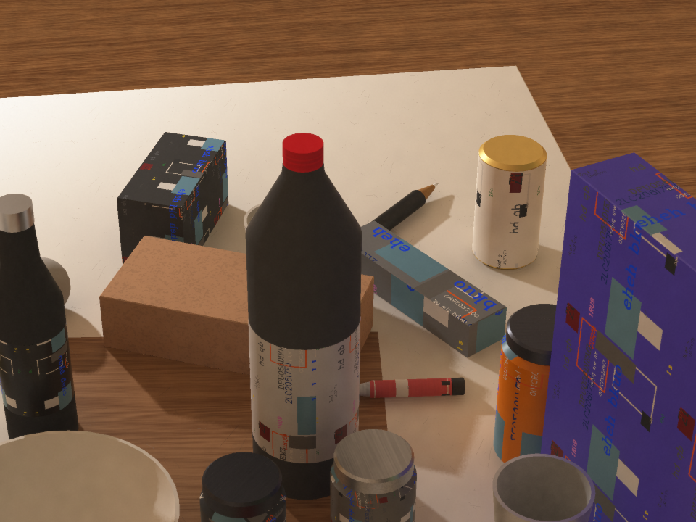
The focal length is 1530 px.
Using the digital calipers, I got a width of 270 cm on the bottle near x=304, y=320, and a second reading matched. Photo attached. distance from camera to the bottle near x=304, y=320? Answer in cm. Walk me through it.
270 cm can't be right, so I'll go by the picture.
Physical size ≈ 8.6 cm
Endpoints: (248, 316), (359, 316)
Apparent size = 359 − 248 = 111 px
Depth = focal length × physical size / apparent size = 1530 × 8.6 / 111 = 118.5 cm
